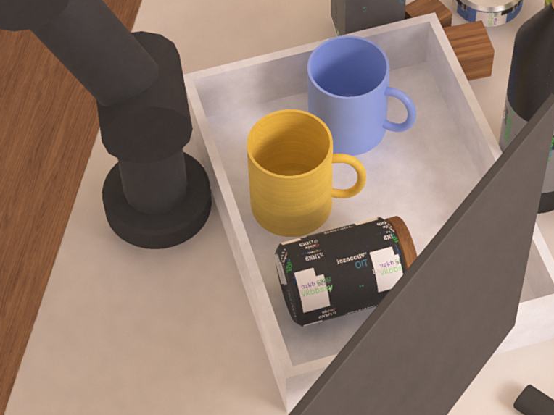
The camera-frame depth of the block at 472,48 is 1.77 m.
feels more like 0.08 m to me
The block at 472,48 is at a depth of 1.77 m.
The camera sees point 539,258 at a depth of 1.59 m.
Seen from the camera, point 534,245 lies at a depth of 1.59 m.
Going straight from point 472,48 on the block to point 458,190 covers 0.17 m.
